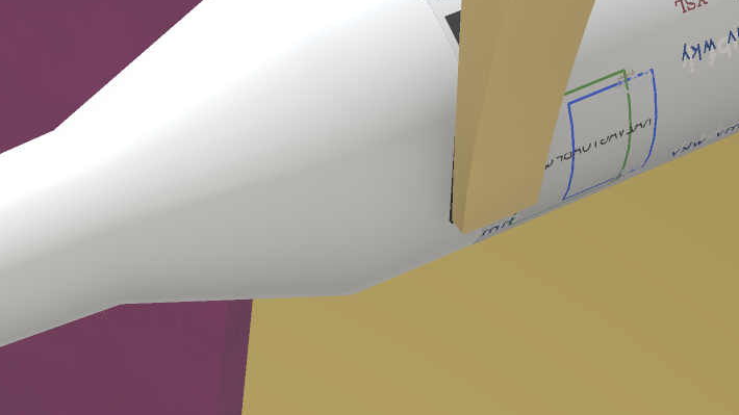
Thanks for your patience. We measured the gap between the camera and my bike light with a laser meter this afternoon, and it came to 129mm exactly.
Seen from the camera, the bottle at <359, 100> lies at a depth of 396mm.
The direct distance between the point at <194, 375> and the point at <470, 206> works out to 613mm.
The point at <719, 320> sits 1676mm from the camera.
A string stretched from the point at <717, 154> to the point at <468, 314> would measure 246mm.
